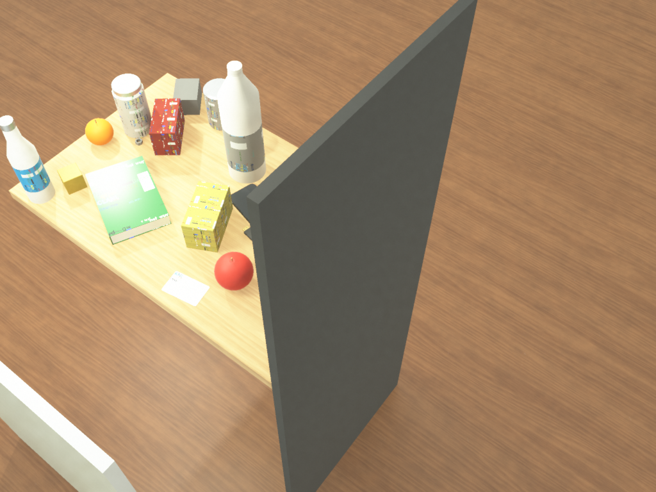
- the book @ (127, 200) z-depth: 157 cm.
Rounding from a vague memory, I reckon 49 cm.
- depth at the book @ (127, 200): 157 cm.
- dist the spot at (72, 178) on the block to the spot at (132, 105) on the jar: 22 cm.
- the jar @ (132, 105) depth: 163 cm.
